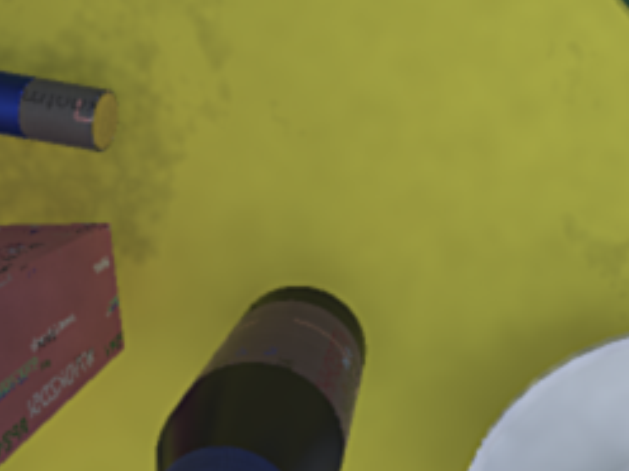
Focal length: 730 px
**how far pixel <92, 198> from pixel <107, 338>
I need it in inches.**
1.7 inches

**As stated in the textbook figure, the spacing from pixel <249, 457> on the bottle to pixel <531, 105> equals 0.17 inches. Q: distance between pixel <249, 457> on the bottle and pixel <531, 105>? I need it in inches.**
0.17 inches can't be right. It looks like about 5 inches.

